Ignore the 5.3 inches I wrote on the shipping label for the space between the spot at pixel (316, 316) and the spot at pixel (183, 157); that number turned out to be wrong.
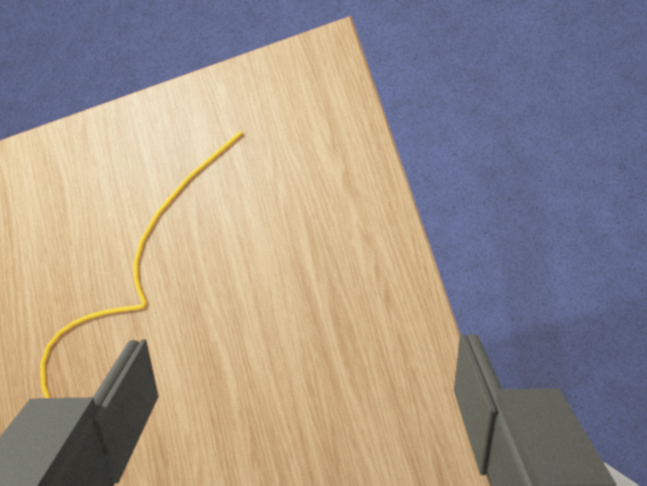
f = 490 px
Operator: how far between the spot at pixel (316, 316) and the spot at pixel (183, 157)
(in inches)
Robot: 7.1 inches
